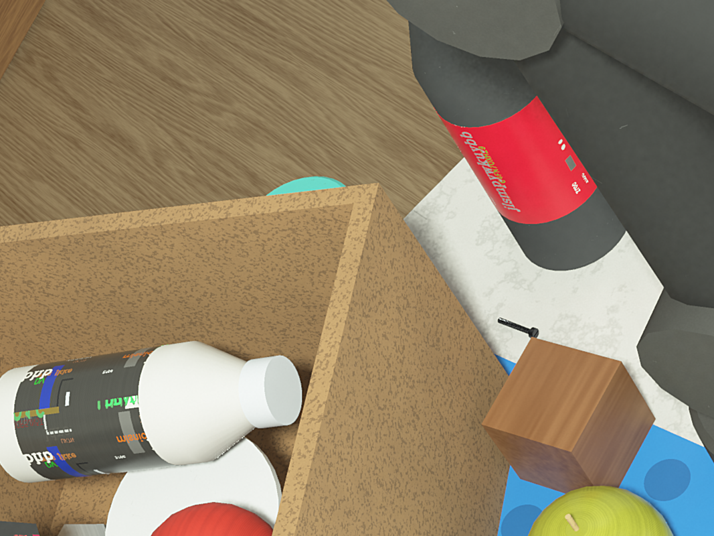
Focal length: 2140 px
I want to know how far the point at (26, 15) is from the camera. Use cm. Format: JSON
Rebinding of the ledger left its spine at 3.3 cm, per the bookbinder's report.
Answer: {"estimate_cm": 261.4}
